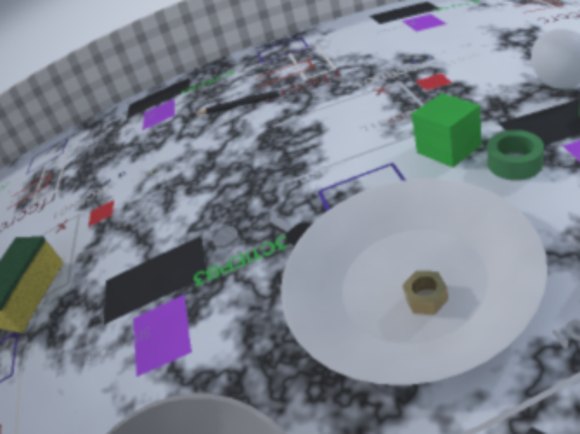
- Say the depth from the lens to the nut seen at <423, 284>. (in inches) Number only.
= 12.5
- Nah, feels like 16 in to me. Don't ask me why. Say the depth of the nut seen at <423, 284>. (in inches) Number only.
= 12.5
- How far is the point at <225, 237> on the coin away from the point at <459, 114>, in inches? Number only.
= 8.8
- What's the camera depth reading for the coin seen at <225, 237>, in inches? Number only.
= 17
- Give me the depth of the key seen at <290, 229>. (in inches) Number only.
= 16.2
